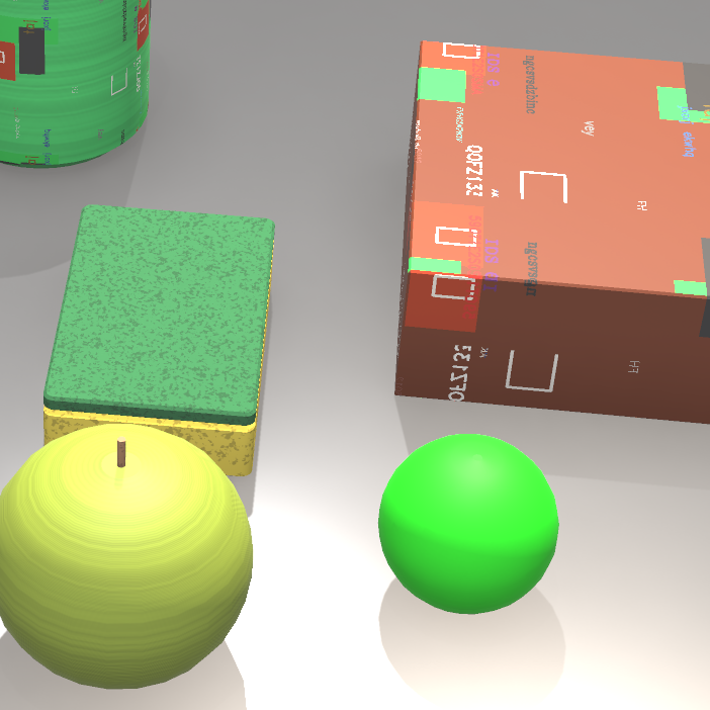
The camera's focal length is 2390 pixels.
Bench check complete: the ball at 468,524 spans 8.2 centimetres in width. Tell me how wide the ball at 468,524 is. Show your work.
Actual size = 8.2 cm (given)
No estimate is needed, so the answer is 8.2 cm.
